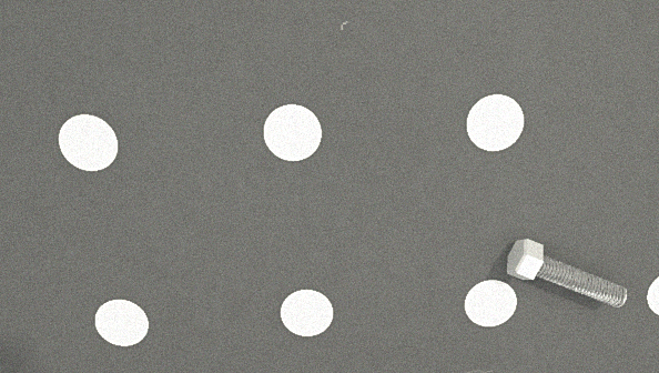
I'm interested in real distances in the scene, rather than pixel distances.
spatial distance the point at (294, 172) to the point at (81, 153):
2 inches
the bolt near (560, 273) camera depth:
7 inches
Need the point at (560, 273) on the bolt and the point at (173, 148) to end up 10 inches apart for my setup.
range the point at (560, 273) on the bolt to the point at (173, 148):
4 inches
